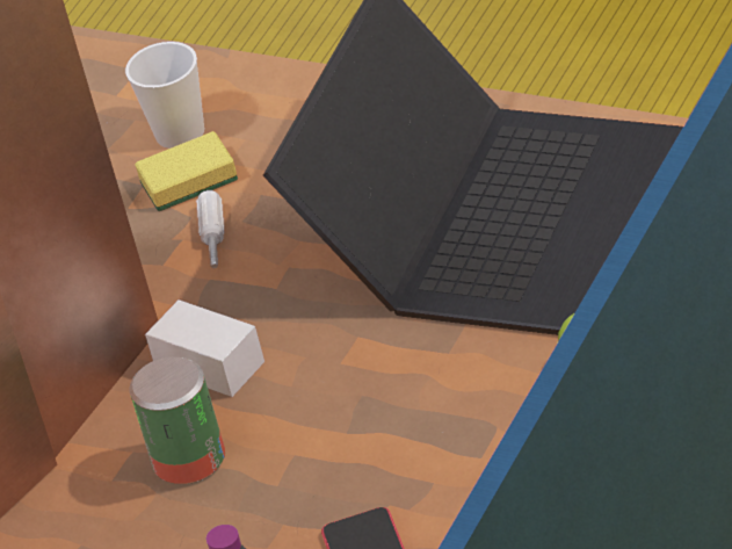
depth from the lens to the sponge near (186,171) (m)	3.91
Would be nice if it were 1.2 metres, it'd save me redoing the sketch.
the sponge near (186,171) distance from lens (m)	3.91
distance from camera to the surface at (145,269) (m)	3.84
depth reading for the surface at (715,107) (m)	3.2
